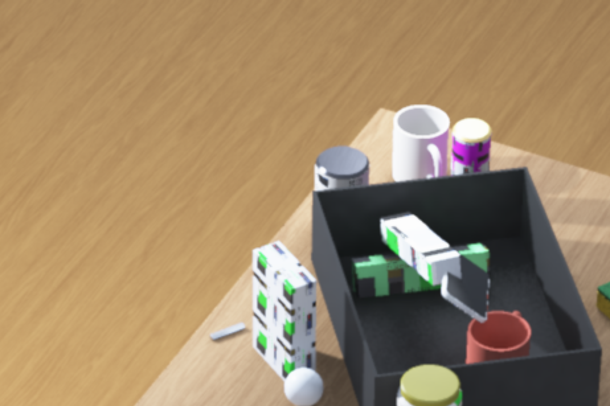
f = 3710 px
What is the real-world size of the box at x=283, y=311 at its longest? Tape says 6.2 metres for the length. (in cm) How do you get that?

6.2 metres can't be right, so I'll go by the picture.
Depth ≈ 486.3 cm
Edges: (285, 247), (285, 381)
Apparent size = 381 − 247 = 134 px
Physical size = depth × apparent size / focal length = 486.3 × 134 / 3710 = 17.6 cm
